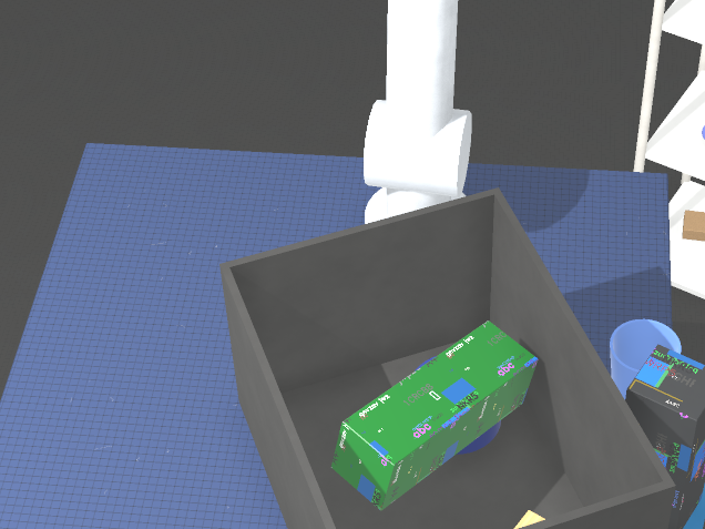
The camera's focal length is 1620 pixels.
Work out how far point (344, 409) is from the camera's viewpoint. 5.7 feet.
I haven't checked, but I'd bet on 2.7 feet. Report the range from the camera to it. 5.7 feet.
